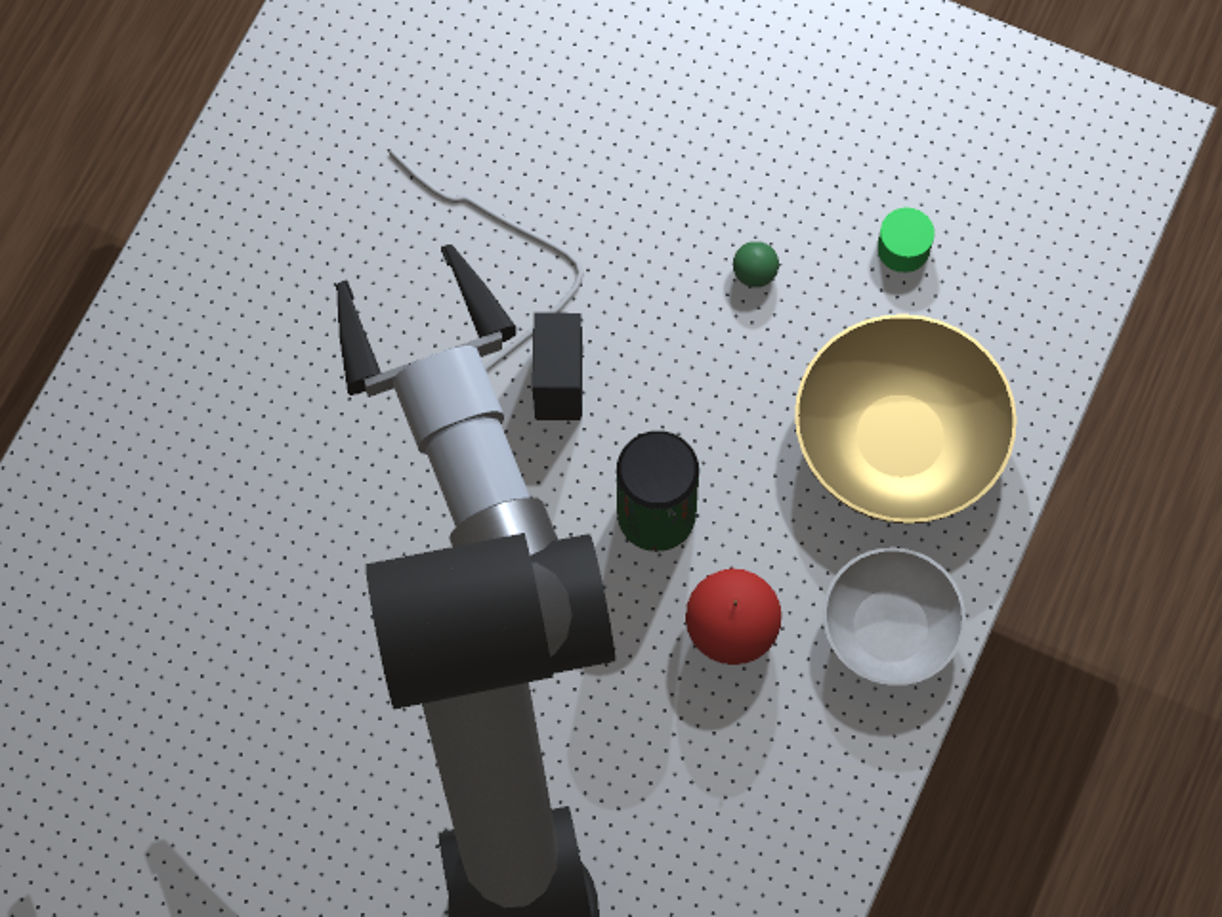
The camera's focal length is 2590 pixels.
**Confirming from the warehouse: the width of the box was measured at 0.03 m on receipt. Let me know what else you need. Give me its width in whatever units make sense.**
0.03 m.

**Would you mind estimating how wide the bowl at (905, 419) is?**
Approx. 0.14 m.

